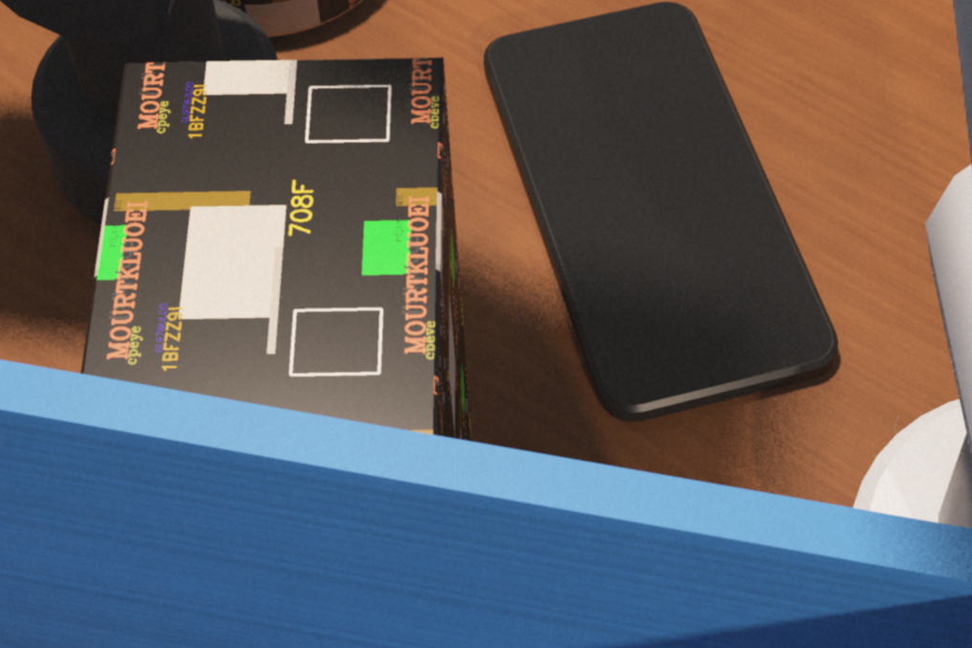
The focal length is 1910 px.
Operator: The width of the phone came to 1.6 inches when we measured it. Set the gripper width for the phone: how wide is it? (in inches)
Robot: 1.6 inches
